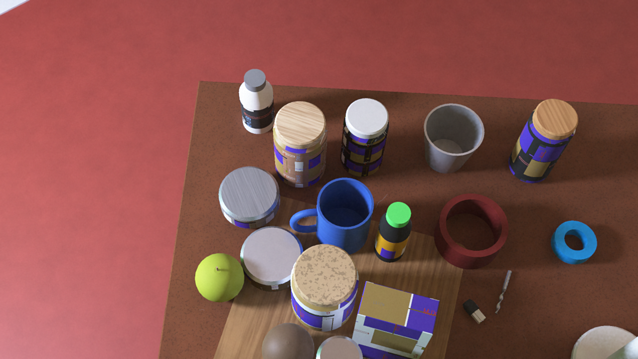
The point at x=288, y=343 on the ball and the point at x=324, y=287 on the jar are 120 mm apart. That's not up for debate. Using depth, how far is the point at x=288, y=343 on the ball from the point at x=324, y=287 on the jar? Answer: 120 mm
